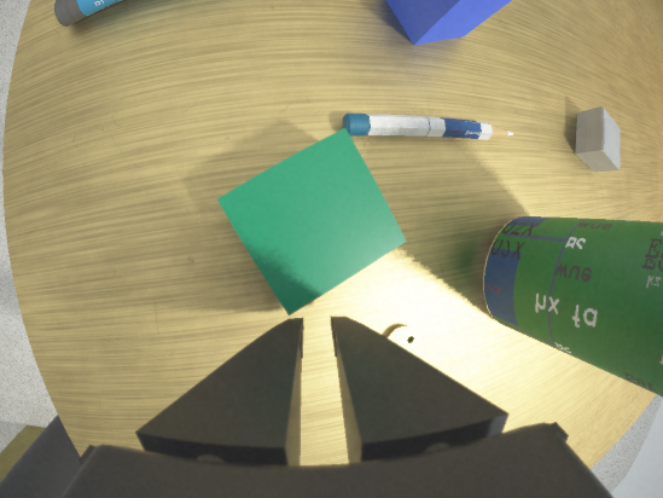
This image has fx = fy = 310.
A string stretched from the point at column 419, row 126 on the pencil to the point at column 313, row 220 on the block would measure 7.1cm.
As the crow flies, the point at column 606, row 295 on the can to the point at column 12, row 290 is 118cm.
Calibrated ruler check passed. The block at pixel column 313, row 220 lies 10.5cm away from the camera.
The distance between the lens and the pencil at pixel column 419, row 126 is 13.2cm.
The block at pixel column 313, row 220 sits 10.5cm from the camera.
